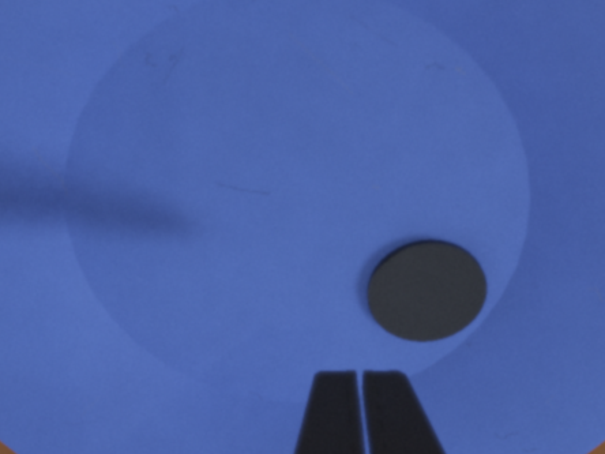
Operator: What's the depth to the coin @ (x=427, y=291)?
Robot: 14 cm
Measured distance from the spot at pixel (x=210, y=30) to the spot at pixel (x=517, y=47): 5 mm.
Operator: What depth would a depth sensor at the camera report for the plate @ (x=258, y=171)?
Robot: 13 cm
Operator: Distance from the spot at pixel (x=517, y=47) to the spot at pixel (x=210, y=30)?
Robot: Roughly 5 cm. The 5 mm figure must have the wrong number or unit.
